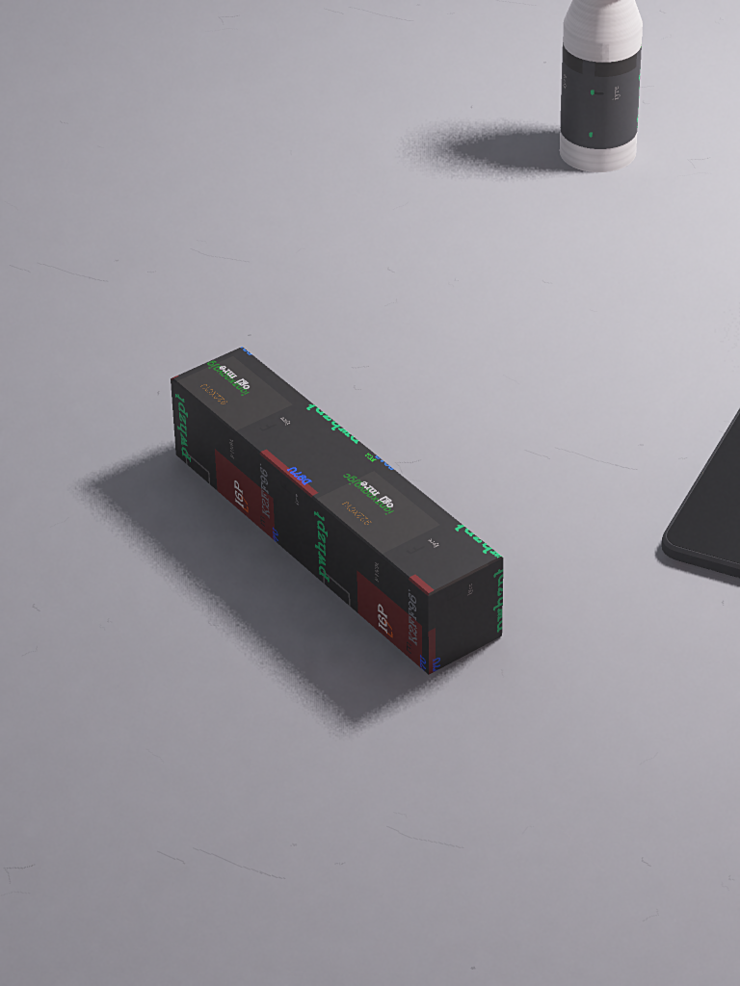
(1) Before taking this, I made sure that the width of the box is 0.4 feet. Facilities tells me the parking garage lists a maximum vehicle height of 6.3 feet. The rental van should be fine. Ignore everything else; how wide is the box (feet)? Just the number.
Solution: 0.4
